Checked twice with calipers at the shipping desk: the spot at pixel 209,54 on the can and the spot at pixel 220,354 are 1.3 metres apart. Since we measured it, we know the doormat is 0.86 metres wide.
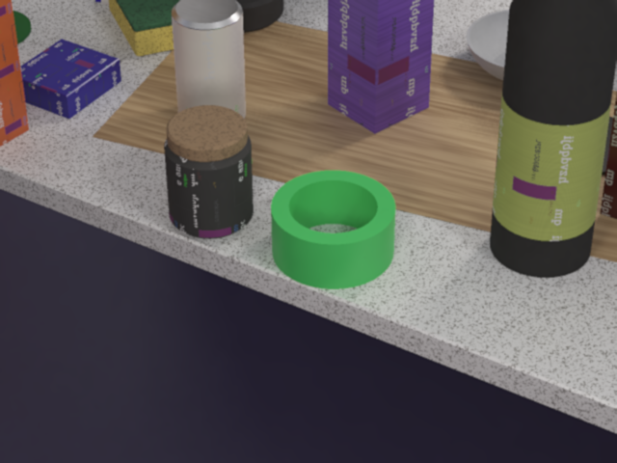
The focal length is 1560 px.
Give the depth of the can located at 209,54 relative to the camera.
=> 1.85 metres
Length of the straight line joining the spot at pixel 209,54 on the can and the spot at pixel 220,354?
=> 1.3 metres
